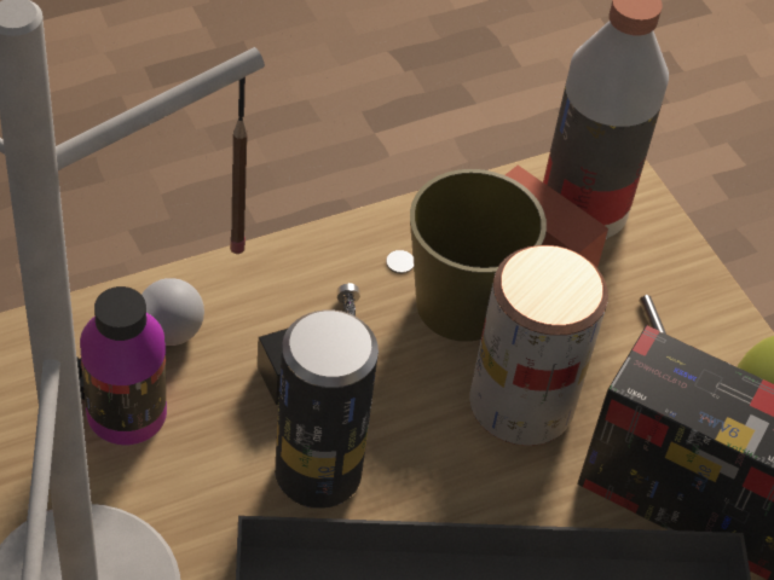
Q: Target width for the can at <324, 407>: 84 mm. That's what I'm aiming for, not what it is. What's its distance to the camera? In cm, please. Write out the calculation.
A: Actual size ≈ 5.1 cm
Edge pixels: (279, 406), (369, 412)
Apparent size = √((369 - 279)² + (412 - 406)²) = 90 px
Focal length ≈ 1700 px
Depth = focal length · actual size / apparent size = 1700 · 5.1 / 90 = 96.3 cm
